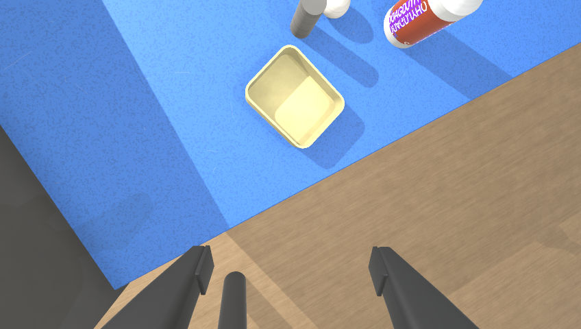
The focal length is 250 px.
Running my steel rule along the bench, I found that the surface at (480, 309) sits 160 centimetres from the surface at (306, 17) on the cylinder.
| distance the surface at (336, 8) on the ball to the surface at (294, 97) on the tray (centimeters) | 12 |
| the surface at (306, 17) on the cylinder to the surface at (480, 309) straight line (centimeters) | 160 |
